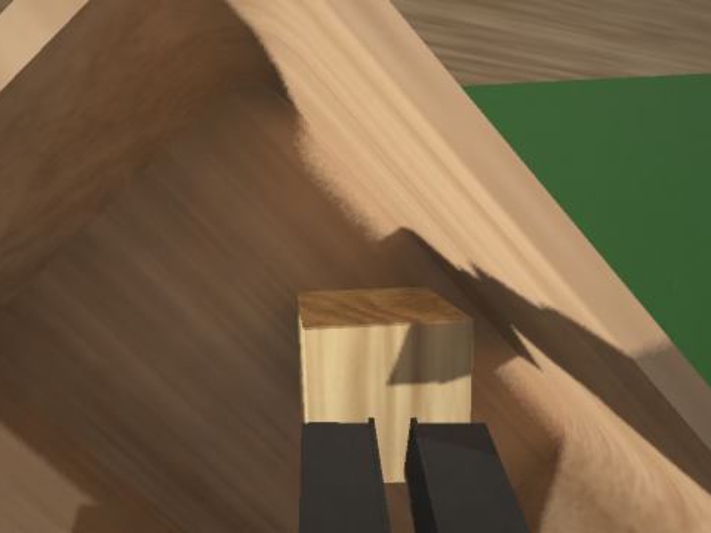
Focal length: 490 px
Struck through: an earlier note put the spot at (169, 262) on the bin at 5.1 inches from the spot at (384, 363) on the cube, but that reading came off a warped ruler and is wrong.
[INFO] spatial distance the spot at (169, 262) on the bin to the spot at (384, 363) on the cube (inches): 2.9
